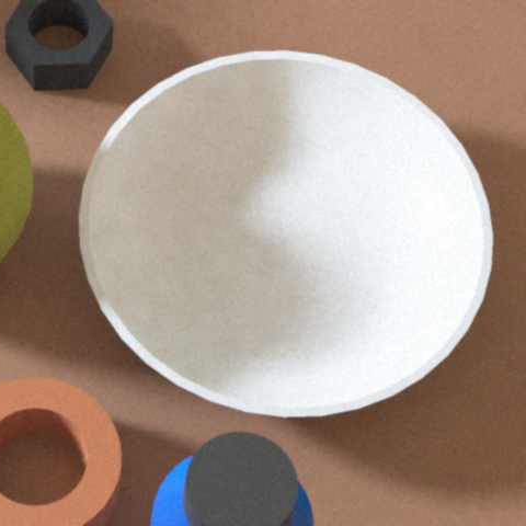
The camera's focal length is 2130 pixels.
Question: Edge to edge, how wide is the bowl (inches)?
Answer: approx. 5.1 inches

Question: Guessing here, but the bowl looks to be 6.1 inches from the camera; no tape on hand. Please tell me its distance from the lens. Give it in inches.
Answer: approx. 27.6 inches

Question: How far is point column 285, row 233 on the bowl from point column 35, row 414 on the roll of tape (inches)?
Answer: approx. 4.2 inches

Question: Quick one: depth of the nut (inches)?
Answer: approx. 28.1 inches

